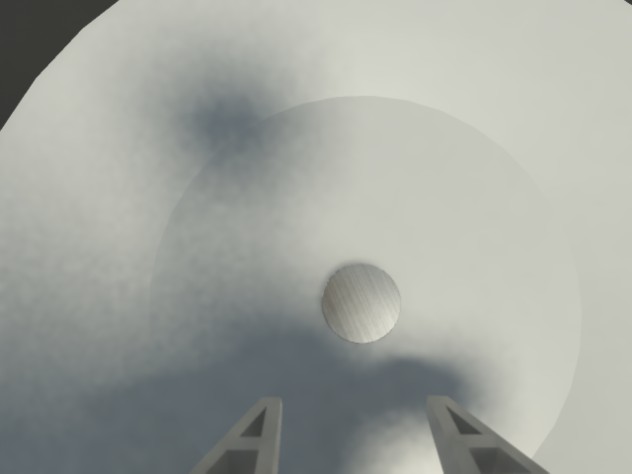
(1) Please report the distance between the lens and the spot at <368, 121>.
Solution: The spot at <368, 121> sits about 130 millimeters away.
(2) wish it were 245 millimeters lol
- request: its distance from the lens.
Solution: Looks like 130 millimeters.
